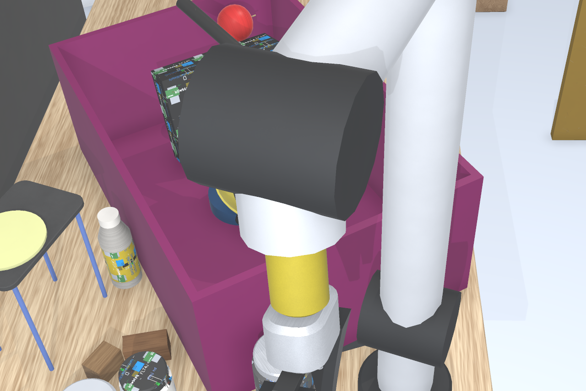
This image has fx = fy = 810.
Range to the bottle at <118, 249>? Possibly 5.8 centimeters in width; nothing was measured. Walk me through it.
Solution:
True span ≈ 4.5 cm
Edge pixels: (102, 252), (133, 243)
Span in pixels = √((133 − 102)² + (252 − 243)²) = 32 px
Depth = focal length × true span ÷ span in pixels = 810 × 4.5 ÷ 32 = 113.9 cm
